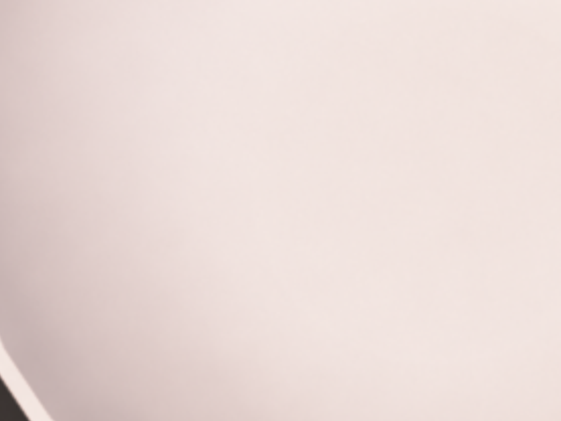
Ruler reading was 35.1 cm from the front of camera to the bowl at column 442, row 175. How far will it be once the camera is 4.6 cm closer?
30.5 cm.
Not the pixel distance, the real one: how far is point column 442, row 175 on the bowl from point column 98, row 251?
Approximately 5.3 cm.
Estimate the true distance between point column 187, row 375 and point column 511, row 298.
Approximately 4.9 cm.
